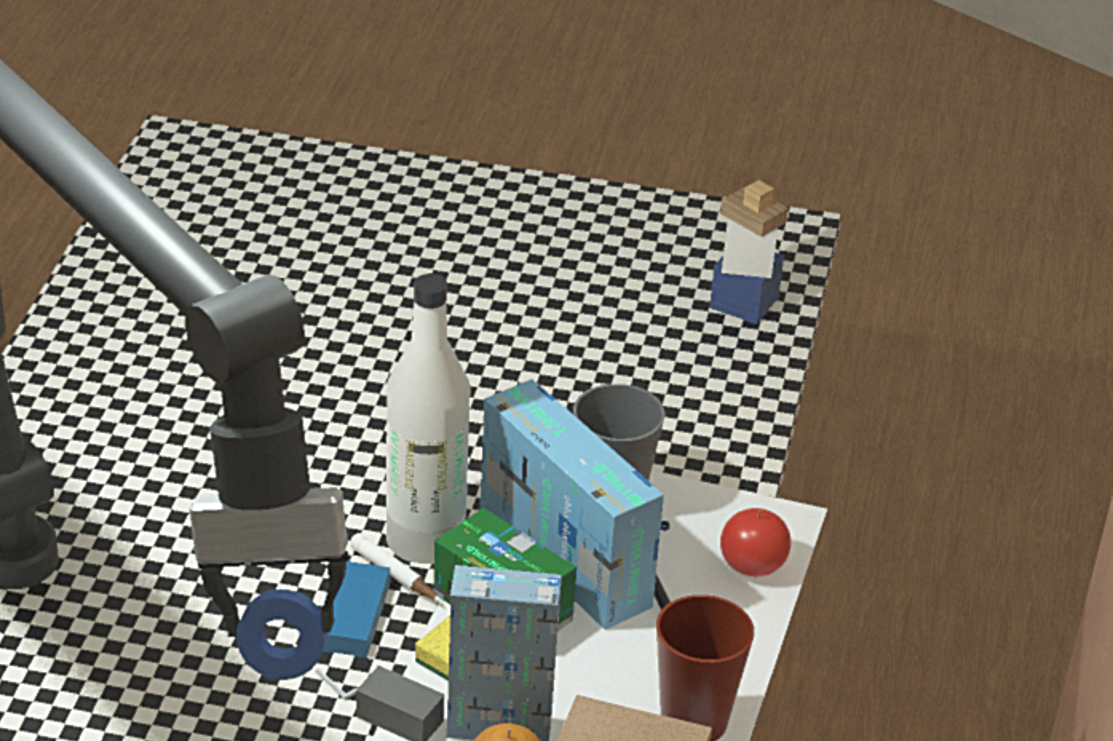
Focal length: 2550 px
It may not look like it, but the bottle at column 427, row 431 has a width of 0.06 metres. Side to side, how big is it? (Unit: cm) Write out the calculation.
Real size = 6.0 cm (from the question)
There's nothing to calculate: the width is 6.0 cm.
